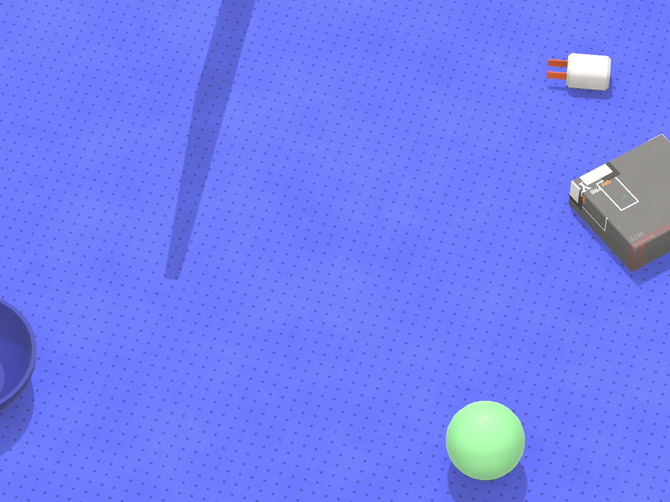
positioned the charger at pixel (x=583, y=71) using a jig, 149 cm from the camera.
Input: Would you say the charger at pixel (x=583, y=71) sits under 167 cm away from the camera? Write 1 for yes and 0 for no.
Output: 1
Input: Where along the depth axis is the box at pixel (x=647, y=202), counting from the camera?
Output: That's 142 cm.
